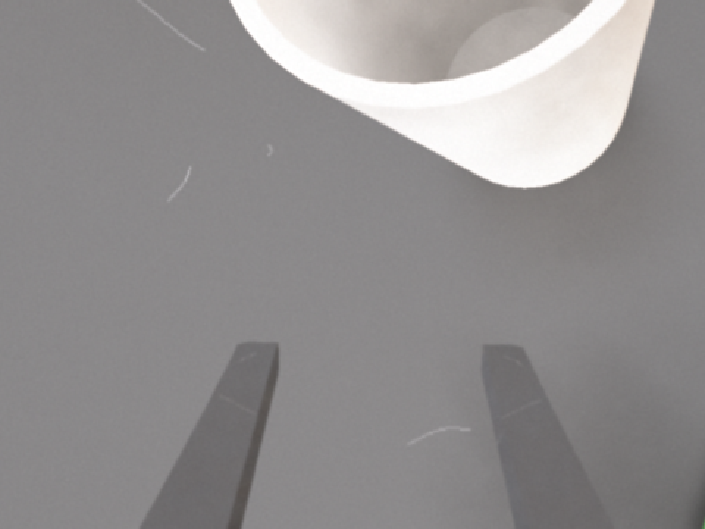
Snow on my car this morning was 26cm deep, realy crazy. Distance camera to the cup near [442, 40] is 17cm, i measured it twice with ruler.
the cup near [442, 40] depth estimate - 17cm
